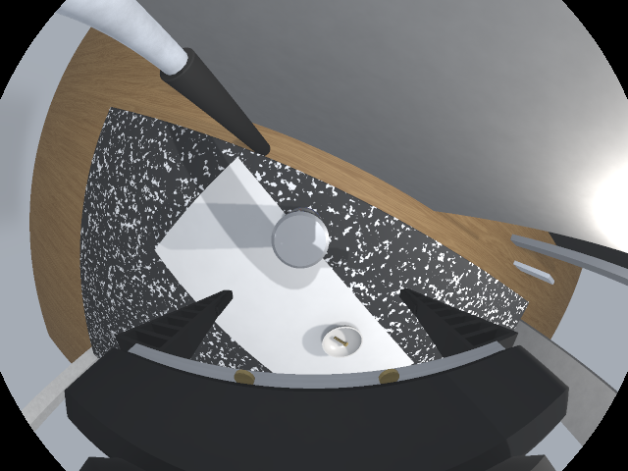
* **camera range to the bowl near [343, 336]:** 39 cm
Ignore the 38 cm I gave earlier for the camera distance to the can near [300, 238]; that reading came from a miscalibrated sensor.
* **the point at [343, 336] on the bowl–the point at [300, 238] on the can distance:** 26 cm
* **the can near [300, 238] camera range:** 23 cm
